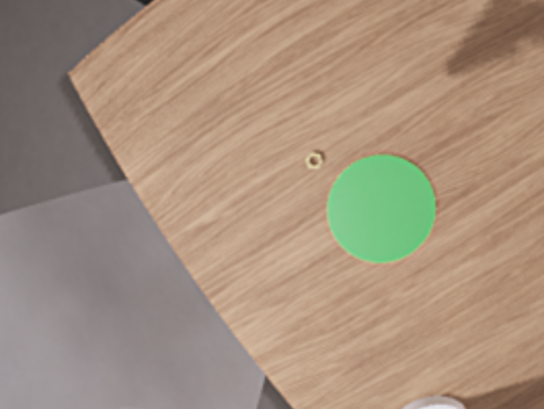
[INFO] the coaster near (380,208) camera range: 0.363 metres
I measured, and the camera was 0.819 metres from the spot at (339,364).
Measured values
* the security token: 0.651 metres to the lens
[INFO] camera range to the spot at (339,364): 0.819 metres
